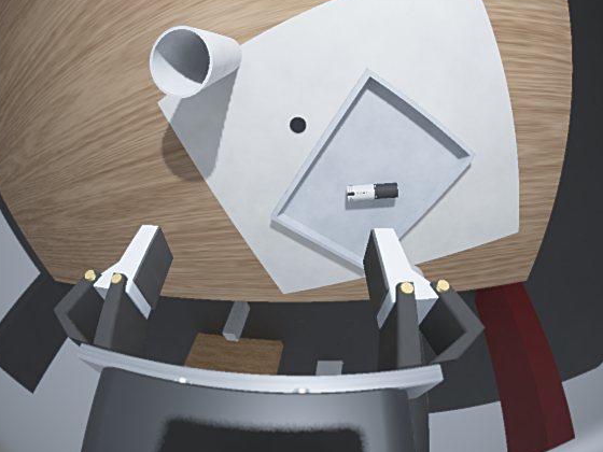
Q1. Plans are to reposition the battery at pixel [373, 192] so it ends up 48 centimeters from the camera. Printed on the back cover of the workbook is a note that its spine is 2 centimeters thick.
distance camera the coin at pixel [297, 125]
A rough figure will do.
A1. 34 centimeters

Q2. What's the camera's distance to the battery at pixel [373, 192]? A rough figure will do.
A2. 36 centimeters

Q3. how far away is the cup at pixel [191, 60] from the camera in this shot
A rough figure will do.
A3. 27 centimeters

